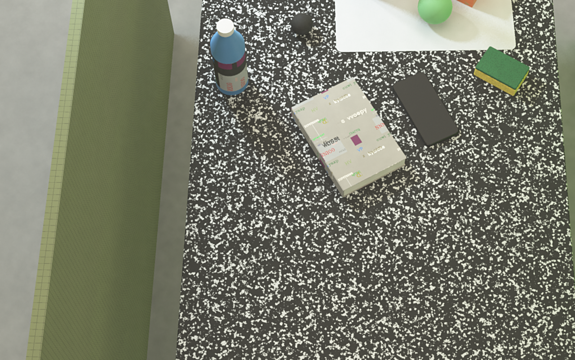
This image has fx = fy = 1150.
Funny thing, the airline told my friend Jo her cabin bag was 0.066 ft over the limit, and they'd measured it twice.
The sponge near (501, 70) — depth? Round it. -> 7 ft
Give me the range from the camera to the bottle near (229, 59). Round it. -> 7 ft
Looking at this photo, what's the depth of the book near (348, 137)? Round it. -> 7 ft
